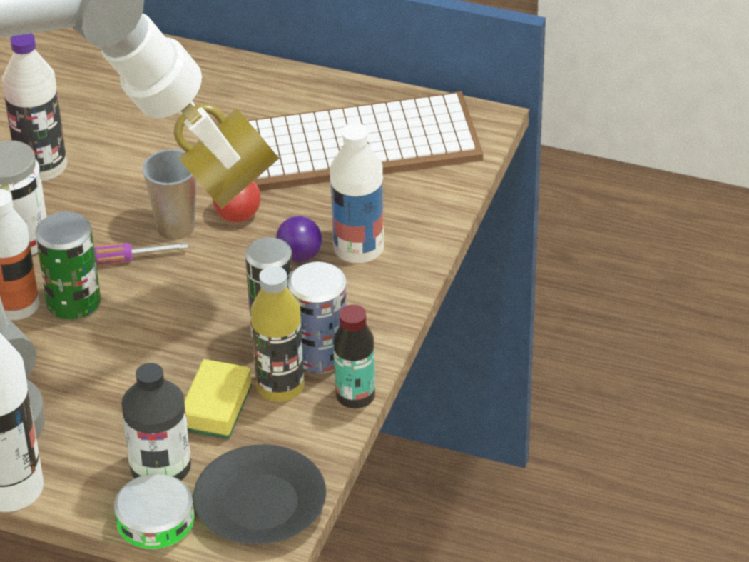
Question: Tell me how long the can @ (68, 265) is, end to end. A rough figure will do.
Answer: 13 cm

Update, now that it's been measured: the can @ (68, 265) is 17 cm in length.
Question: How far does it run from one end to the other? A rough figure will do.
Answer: 17 cm

